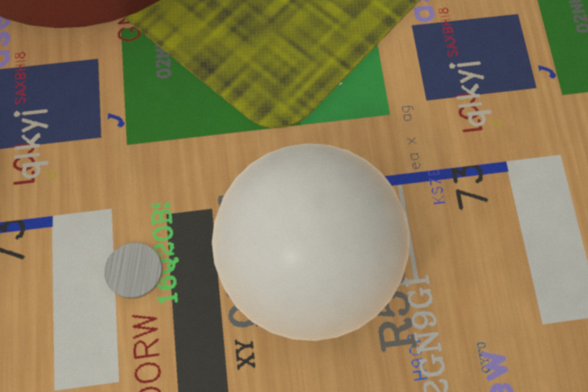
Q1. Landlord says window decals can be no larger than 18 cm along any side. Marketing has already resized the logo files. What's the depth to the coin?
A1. 26 cm

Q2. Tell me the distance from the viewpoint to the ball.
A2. 20 cm

